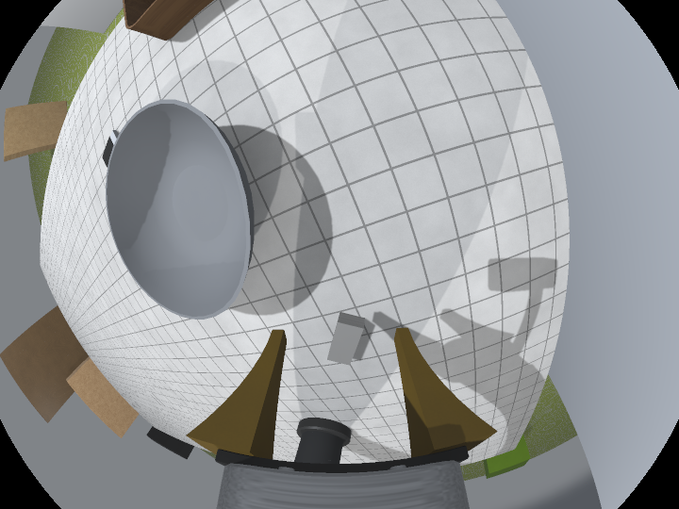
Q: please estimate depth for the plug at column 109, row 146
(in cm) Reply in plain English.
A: The plug at column 109, row 146 sits about 17 centimeters away.
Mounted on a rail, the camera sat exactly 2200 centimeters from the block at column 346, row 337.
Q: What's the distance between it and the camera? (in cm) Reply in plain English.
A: 2200 centimeters can't be right. It looks like about 20.4 centimeters.
